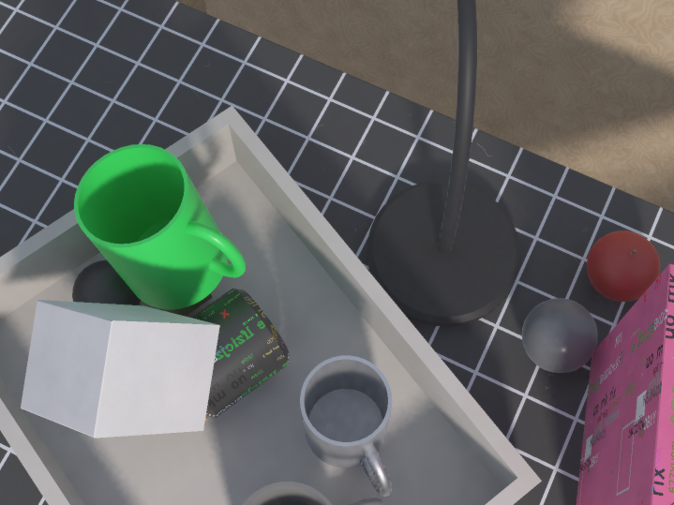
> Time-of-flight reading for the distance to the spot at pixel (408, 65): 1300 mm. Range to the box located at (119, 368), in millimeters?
approximately 623 mm
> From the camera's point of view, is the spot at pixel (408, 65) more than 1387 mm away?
nope
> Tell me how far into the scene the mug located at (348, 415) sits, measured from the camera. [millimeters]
approximately 773 mm
